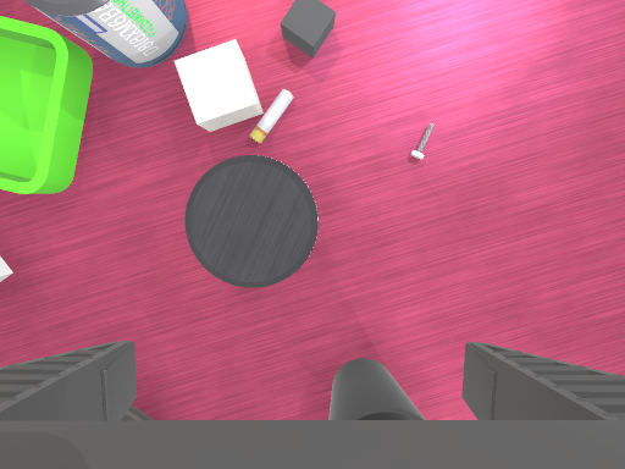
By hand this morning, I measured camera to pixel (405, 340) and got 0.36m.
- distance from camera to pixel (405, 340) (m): 0.36
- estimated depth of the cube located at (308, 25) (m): 0.306
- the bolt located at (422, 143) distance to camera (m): 0.337
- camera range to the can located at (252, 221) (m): 0.238
